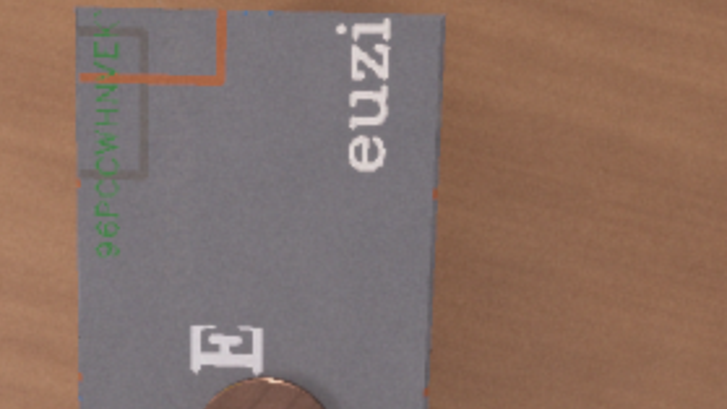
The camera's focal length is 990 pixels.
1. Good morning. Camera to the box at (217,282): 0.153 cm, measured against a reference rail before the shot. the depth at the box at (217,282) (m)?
I think there's been a mix-up: it looks like 0.153 meters, not 0.153 cm.
